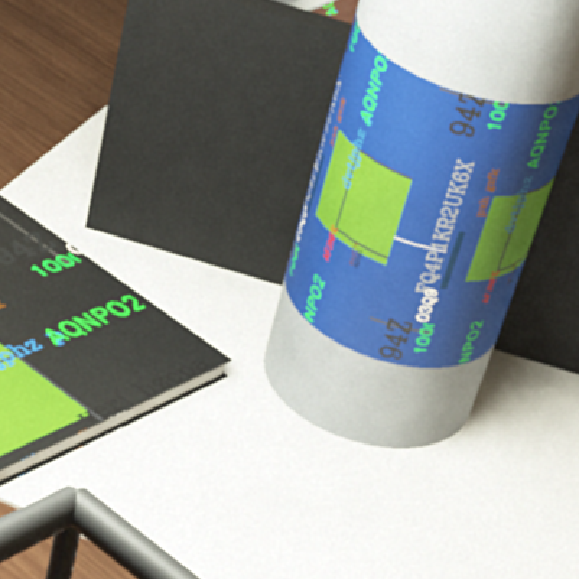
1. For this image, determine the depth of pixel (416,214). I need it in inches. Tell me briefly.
26.7 in or so.
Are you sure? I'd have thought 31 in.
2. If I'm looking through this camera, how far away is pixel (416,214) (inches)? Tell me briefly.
26.7 in or so.
